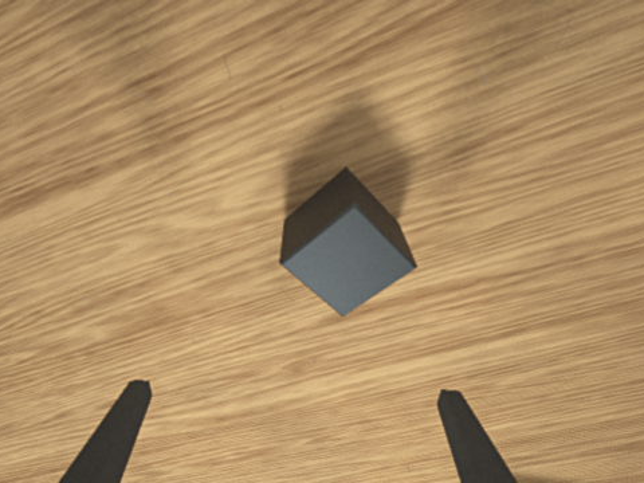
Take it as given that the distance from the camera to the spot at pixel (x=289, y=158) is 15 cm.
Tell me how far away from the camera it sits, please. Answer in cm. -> 15 cm
